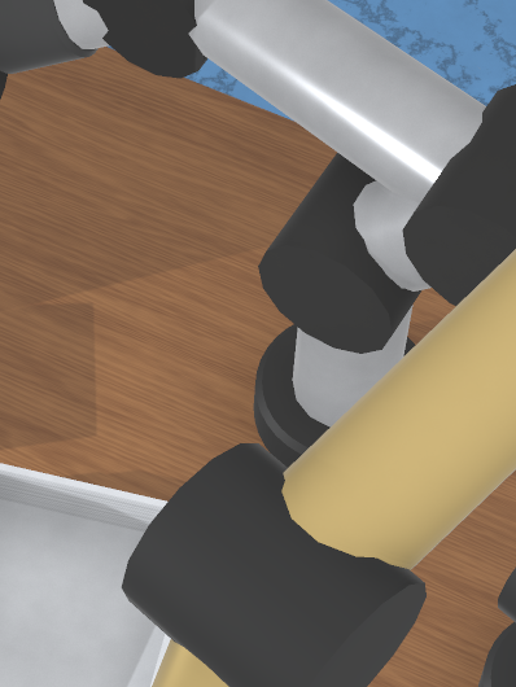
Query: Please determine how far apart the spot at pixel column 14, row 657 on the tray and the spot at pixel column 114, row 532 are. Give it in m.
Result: around 0.1 meters
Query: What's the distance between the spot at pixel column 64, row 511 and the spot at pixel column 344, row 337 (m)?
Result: around 0.222 meters
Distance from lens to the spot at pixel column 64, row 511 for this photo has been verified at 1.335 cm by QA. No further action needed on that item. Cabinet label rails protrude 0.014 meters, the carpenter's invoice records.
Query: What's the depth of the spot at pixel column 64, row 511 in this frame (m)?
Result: I think there's been a mix-up: it looks like 1.335 meters, not 1.335 cm.
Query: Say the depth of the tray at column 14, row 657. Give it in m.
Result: around 1.286 meters
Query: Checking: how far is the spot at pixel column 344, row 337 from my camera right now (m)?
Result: around 1.227 meters
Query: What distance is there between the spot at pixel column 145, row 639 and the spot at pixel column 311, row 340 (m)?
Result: around 0.2 meters
